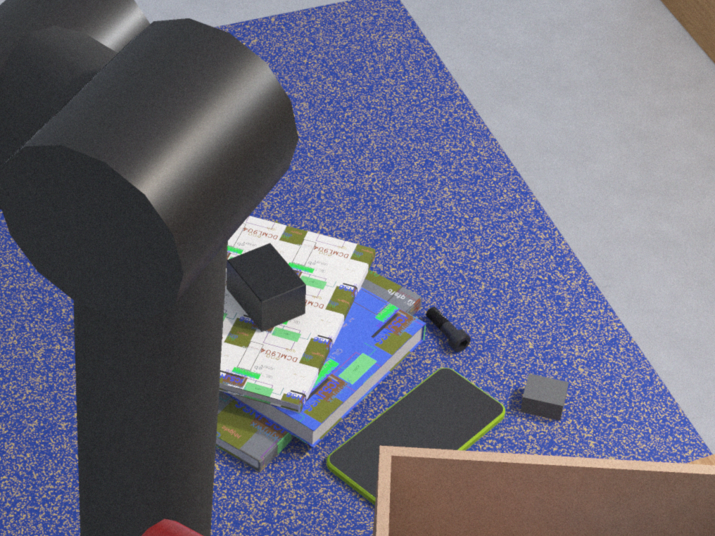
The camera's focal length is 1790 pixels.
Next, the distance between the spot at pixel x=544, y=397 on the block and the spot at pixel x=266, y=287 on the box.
255 mm
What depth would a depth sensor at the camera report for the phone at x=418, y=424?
1512 mm
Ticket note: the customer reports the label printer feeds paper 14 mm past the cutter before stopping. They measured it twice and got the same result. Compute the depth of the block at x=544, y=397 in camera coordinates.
1526 mm
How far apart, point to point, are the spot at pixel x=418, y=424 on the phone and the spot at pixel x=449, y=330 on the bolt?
110 mm
